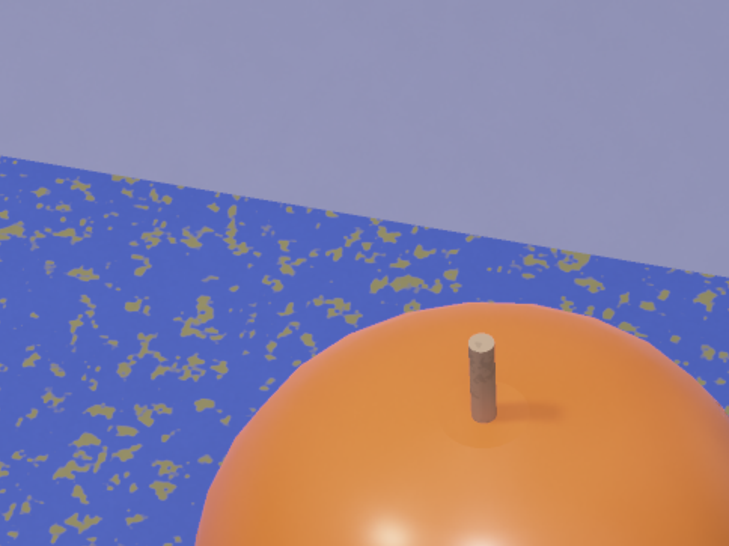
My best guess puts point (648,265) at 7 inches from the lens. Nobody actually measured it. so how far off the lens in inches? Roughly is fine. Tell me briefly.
Point (648,265) is at a depth of 17 inches.
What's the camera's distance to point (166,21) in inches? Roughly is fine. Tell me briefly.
The distance between the lens and point (166,21) is 18 inches.
